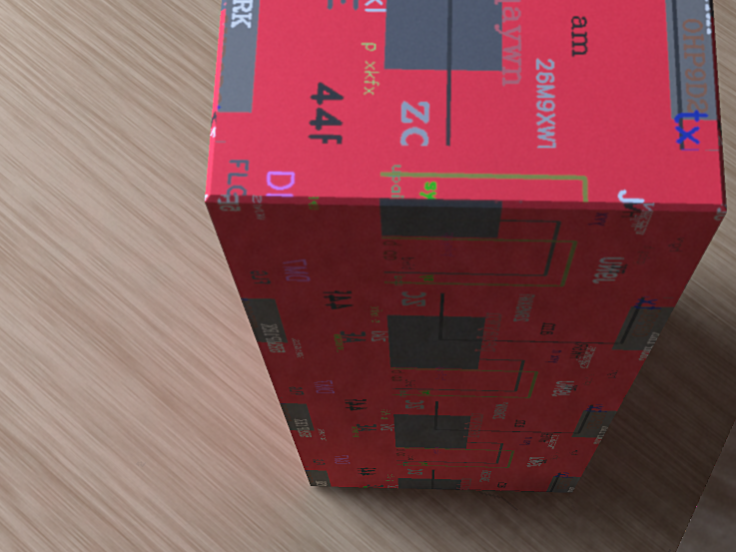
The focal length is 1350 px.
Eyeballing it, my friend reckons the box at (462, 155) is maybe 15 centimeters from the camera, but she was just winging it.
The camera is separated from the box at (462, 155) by 18 centimeters.
